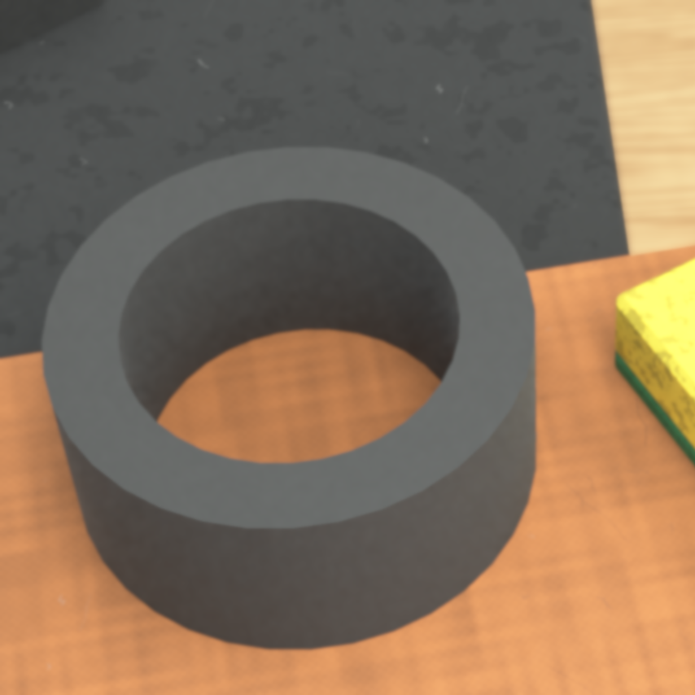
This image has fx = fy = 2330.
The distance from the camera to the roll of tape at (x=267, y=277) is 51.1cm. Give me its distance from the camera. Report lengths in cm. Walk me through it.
Distance = 51.1 cm (as stated)
There's nothing to calculate: the depth is 51.1 cm.
